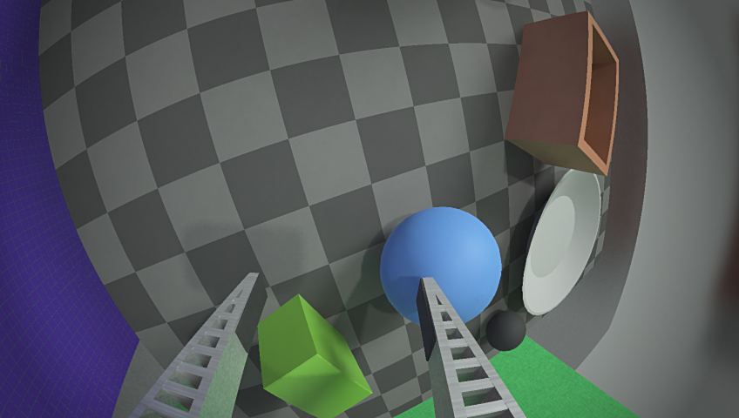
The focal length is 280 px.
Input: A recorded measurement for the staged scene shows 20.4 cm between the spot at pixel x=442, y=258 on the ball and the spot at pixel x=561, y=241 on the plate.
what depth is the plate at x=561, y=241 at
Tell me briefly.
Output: That's 22.6 cm.
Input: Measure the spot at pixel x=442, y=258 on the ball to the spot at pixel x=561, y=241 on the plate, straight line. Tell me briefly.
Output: 20.4 cm
